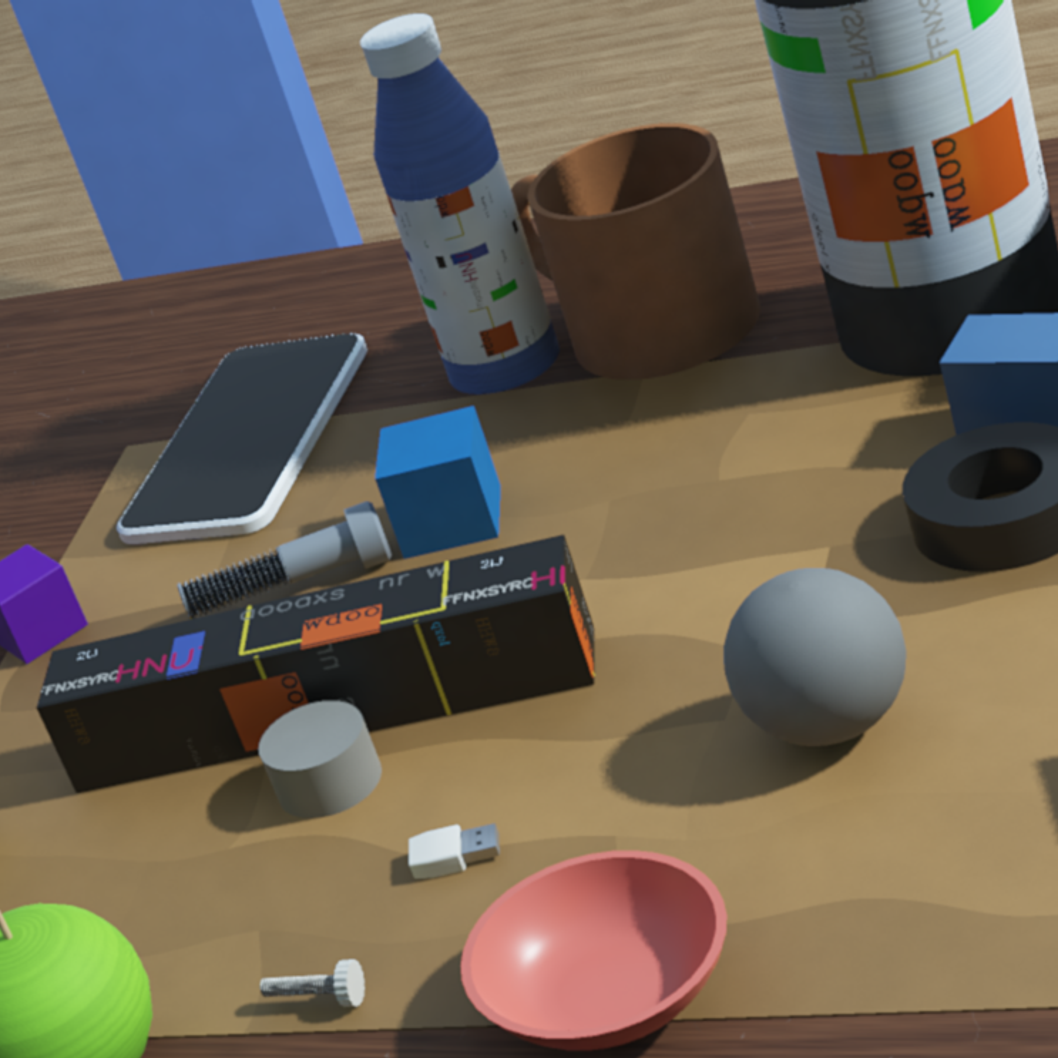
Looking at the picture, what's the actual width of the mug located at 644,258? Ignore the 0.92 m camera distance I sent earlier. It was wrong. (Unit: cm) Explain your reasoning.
Distance ≈ 105.8 cm
Opposite edges: (553, 280), (738, 223)
Size in the image = √((738 − 553)² + (280 − 223)²) = 194 px
Focal length ≈ 2600 px
Actual size = distance × size in the image ÷ focal length = 105.8 × 194 ÷ 2600 = 7.9 cm
